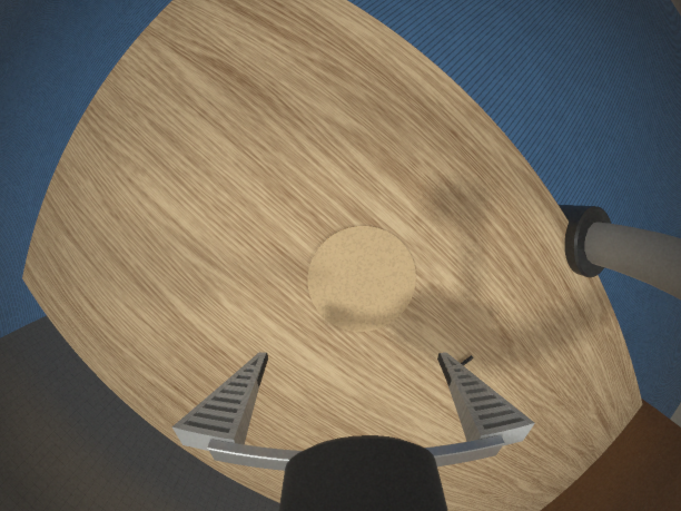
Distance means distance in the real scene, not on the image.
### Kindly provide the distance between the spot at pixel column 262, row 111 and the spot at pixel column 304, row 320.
In the real scene, the spot at pixel column 262, row 111 and the spot at pixel column 304, row 320 are separated by 20.6 cm, point to point.

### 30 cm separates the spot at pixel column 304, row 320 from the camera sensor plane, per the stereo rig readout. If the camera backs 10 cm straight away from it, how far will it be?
Going by the figure you gave, it's 40 cm.

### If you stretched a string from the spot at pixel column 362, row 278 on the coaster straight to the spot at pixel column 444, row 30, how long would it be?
From the spot at pixel column 362, row 278 on the coaster to the spot at pixel column 444, row 30 it is 114.6 cm.

